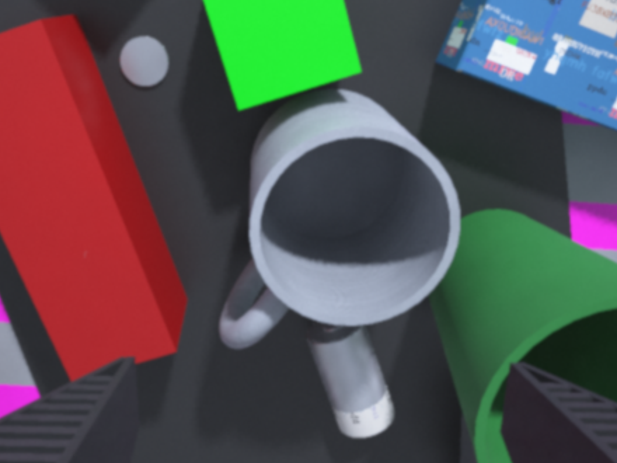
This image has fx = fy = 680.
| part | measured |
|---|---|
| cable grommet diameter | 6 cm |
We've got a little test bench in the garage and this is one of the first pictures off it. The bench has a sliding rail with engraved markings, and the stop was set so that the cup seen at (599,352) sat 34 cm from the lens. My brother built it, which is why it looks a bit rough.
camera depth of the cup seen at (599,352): 34 cm
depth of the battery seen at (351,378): 37 cm
